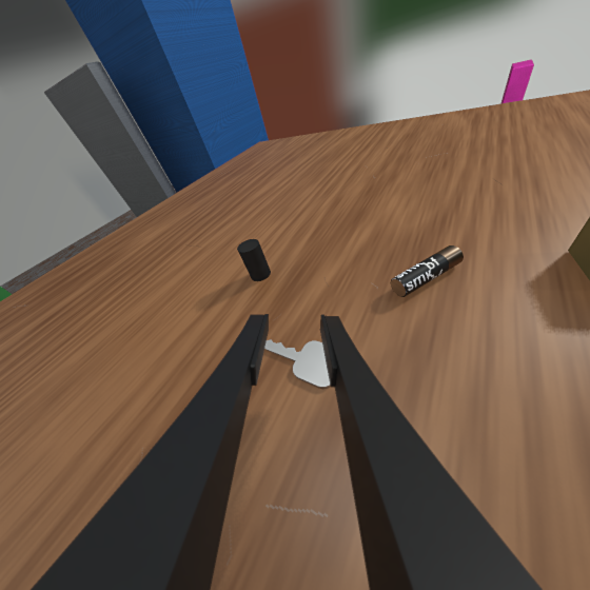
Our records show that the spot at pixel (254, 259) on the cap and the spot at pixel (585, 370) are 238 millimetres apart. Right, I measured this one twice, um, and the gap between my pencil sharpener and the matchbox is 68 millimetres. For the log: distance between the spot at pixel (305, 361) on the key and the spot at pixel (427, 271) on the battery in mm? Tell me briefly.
119 millimetres
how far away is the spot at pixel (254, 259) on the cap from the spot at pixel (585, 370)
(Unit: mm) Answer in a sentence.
The answer is 238 millimetres.
